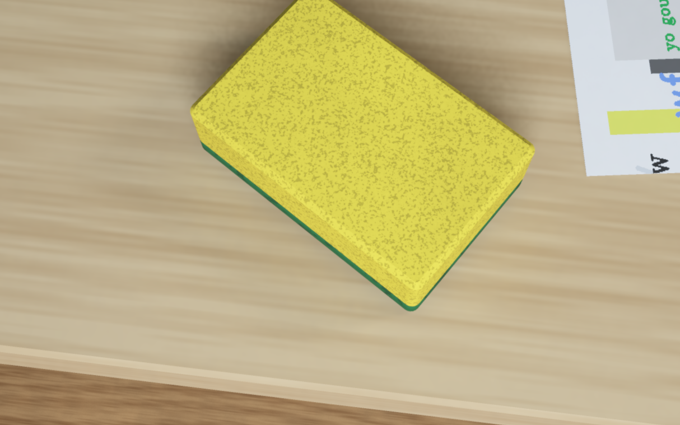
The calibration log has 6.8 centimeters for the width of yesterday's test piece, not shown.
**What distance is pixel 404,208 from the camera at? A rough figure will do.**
31 centimeters.

